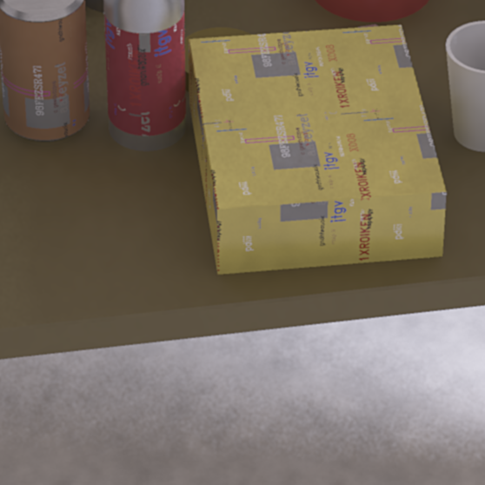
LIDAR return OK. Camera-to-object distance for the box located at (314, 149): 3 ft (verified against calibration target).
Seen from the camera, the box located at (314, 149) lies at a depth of 3 ft.
